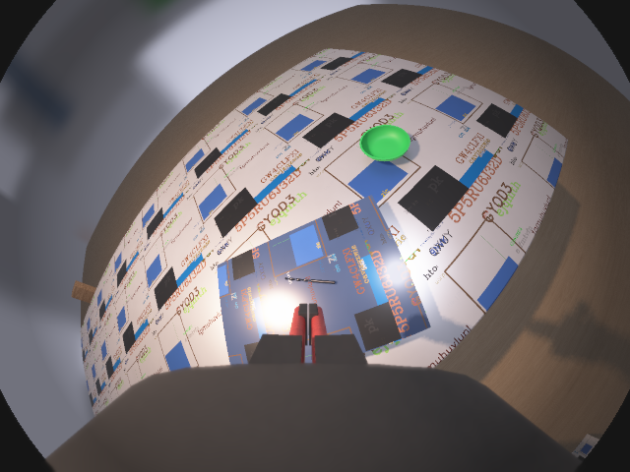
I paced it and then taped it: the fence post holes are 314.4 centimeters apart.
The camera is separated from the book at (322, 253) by 25.8 centimeters.
